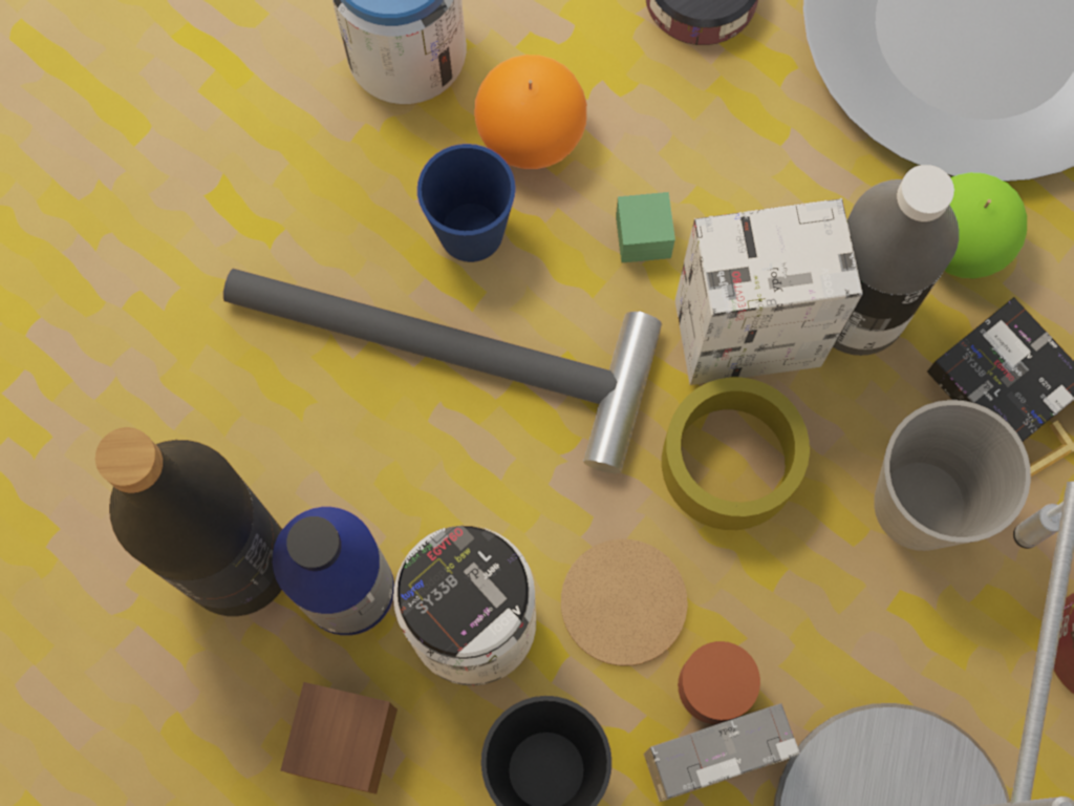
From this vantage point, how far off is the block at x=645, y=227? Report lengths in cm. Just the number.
112.2
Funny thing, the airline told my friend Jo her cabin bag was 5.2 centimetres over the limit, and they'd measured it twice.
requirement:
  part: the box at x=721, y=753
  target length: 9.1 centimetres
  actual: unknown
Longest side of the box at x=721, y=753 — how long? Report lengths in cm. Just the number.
9
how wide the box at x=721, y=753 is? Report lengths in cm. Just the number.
3.3
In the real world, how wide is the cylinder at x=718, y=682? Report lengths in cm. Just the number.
5.4
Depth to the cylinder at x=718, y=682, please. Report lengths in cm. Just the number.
103.4
